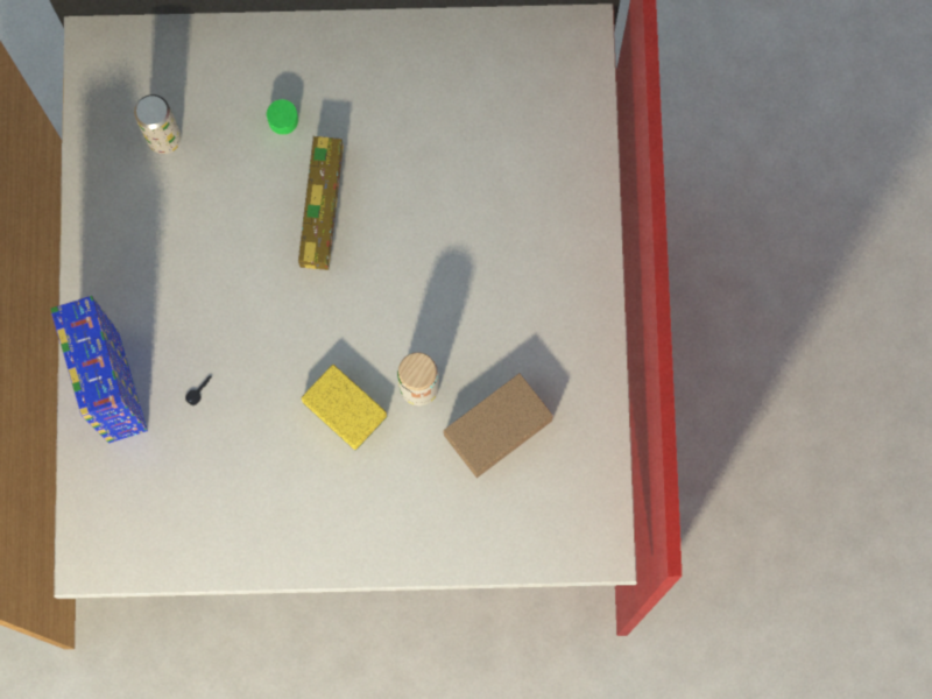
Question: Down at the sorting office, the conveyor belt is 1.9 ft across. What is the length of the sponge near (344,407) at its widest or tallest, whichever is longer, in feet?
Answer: 0.4 ft

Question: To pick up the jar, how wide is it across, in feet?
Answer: 0.2 ft

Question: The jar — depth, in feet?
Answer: 10 ft

